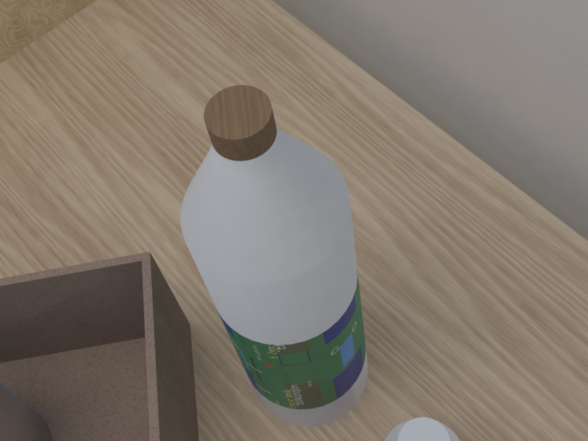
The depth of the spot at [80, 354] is 0.646 meters.
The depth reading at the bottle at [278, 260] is 0.394 meters.
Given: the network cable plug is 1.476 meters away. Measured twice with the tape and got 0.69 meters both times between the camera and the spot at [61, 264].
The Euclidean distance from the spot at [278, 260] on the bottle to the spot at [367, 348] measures 0.249 meters.
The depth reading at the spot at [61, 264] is 0.69 meters.
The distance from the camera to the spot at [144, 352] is 0.636 meters.
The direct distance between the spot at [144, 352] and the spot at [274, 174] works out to 0.311 meters.
